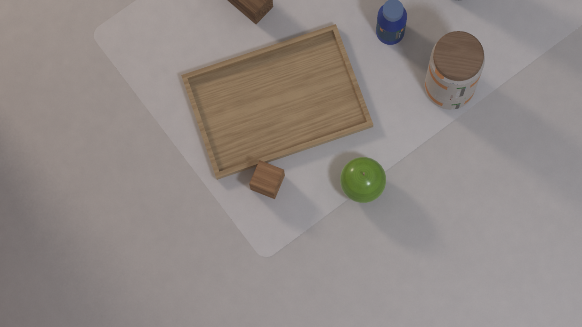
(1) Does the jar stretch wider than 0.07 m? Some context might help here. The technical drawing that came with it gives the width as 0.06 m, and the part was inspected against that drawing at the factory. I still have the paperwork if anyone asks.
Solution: Nope.
